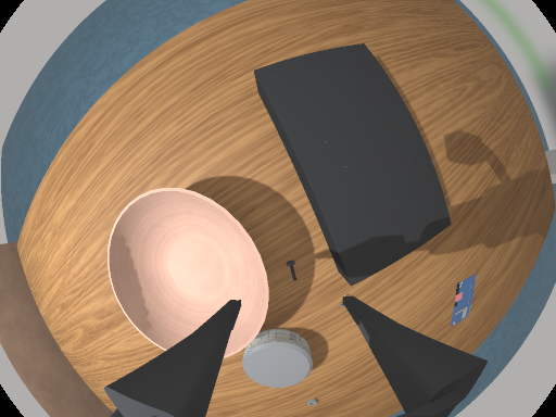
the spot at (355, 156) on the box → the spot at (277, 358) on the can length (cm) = 23.1
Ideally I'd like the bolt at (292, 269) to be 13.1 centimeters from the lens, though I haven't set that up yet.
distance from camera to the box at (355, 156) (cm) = 17.3
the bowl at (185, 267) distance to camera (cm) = 22.2
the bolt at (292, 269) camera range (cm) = 21.8
